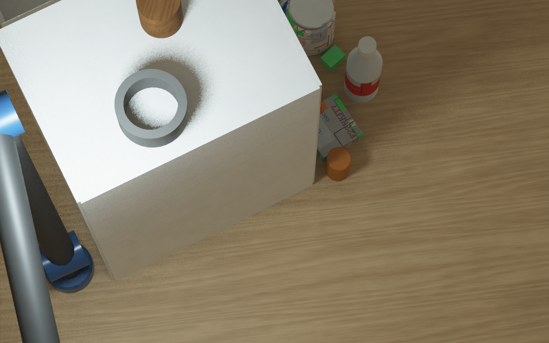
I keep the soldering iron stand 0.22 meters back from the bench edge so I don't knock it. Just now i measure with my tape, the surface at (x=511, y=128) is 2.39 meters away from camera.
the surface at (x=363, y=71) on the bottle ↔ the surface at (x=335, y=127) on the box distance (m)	0.11
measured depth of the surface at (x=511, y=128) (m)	2.39
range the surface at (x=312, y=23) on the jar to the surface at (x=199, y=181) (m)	0.34
